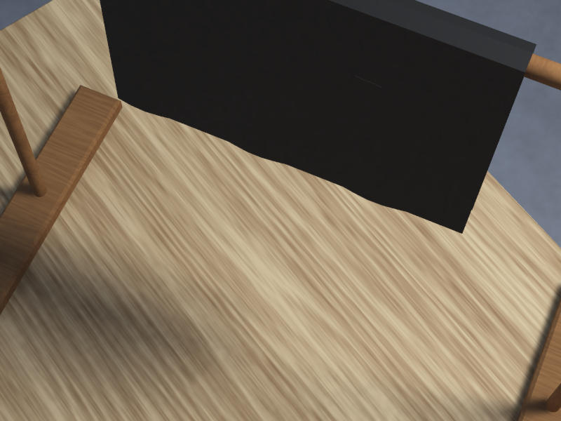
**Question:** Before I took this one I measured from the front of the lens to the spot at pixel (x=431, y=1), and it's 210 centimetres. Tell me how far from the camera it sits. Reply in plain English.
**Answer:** Depth: 210 centimetres.

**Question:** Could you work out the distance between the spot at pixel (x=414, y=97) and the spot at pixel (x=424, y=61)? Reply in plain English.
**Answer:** It comes to 2.9 centimetres.

